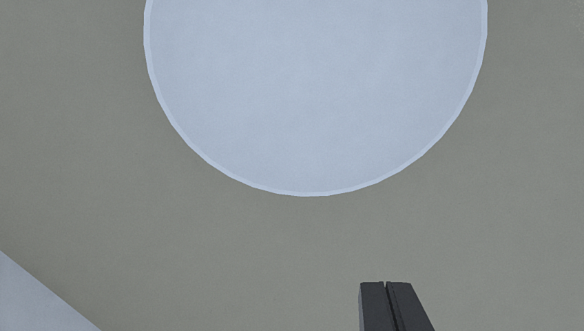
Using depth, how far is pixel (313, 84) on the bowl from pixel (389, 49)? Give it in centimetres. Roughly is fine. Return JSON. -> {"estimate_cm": 5}
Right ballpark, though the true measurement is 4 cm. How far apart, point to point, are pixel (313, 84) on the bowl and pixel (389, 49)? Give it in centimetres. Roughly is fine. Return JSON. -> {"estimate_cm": 4}
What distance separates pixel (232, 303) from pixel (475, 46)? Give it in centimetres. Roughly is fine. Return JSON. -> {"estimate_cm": 21}
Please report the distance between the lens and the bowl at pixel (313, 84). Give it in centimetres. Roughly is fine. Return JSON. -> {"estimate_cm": 24}
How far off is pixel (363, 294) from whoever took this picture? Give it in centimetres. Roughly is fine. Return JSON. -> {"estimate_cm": 10}
